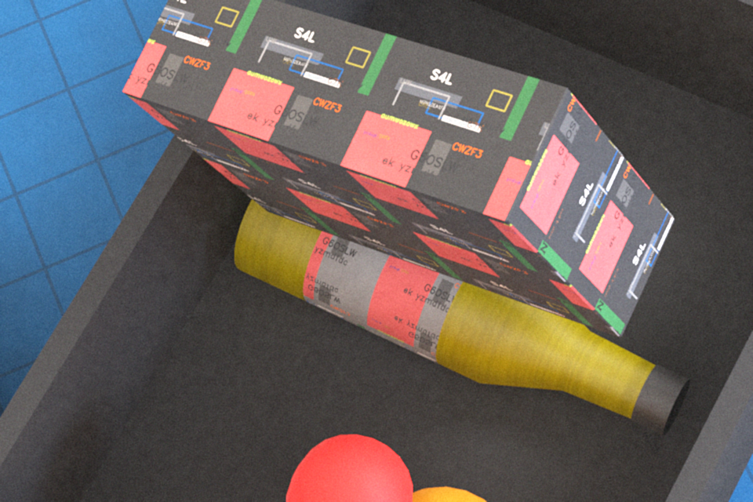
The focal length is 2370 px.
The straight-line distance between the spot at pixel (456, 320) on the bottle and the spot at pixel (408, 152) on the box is 18 centimetres.
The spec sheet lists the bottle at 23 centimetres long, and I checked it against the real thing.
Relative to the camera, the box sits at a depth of 96 centimetres.
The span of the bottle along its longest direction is 23 centimetres.
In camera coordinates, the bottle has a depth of 113 centimetres.
